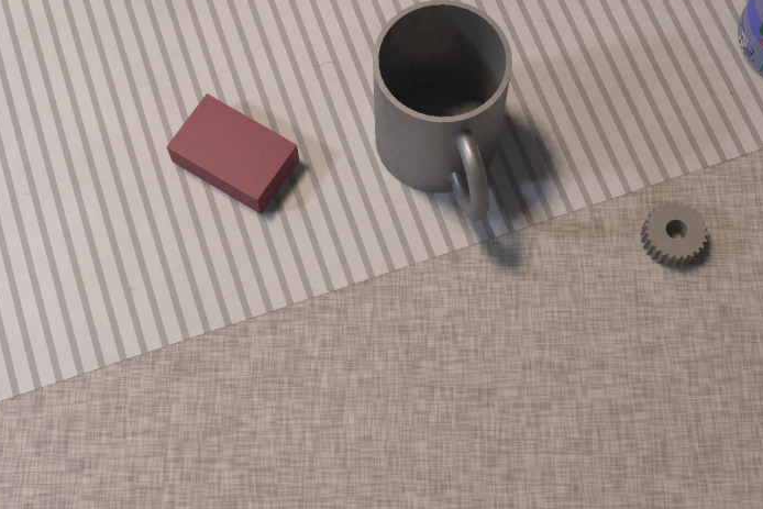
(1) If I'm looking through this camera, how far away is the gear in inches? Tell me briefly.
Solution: Roughly 26.7in from the viewpoint.
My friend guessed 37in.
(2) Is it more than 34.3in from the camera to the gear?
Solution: No
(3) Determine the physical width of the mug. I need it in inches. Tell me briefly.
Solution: About 2.7in across.
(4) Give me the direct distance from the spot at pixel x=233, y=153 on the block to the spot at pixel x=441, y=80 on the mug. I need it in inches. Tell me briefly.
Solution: Approximately 5.1in.
